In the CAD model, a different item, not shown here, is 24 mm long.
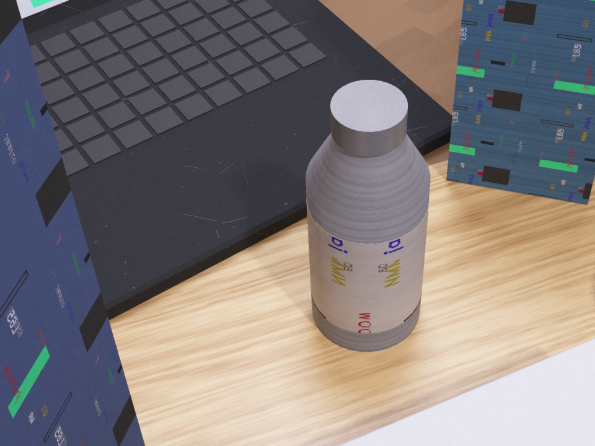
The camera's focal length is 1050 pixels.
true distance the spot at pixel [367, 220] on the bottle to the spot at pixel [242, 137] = 166 mm
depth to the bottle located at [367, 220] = 418 mm
